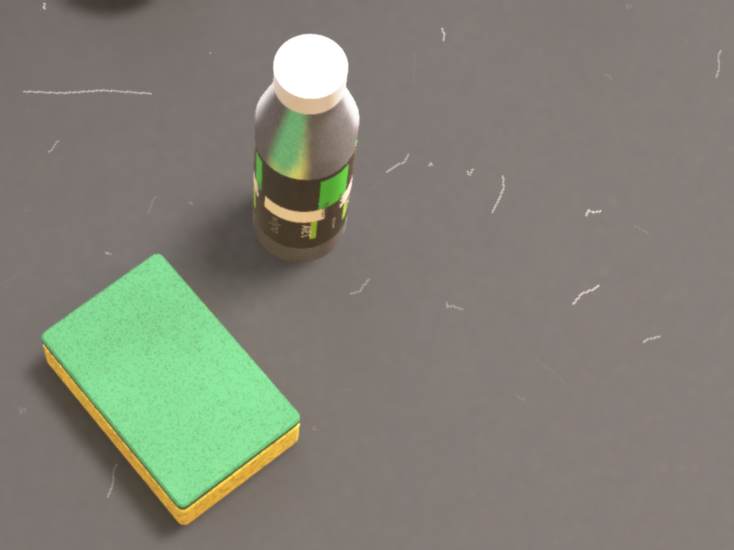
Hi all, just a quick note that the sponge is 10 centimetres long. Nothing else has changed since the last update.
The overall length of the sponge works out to 10 centimetres.
